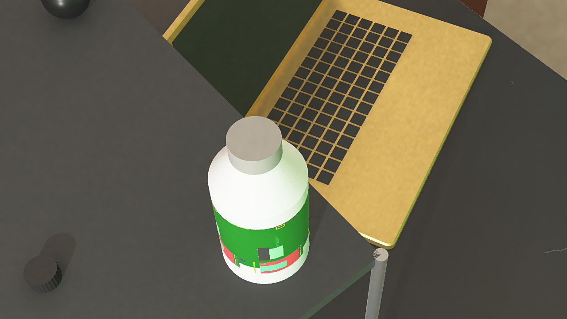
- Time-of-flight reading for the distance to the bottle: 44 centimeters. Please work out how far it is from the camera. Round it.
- 44 centimeters
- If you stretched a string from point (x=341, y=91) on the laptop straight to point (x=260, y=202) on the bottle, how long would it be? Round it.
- 60 centimeters
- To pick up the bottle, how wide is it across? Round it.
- 6 centimeters
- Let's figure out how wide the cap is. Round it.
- 2 centimeters
